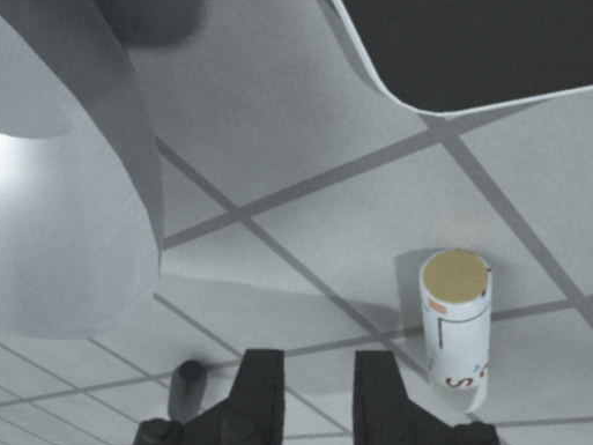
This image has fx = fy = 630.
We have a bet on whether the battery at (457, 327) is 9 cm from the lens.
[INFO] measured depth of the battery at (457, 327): 13 cm
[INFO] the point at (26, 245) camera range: 14 cm
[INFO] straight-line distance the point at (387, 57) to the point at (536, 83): 2 cm
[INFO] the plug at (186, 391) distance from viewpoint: 21 cm
